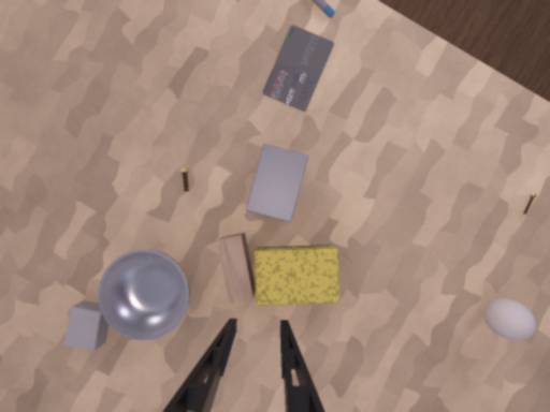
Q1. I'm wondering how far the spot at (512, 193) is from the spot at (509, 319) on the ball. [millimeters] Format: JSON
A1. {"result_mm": 136}

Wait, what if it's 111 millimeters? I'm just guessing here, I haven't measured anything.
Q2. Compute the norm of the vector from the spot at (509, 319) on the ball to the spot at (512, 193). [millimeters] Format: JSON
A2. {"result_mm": 136}

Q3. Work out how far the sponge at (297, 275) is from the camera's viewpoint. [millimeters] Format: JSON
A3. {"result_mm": 249}

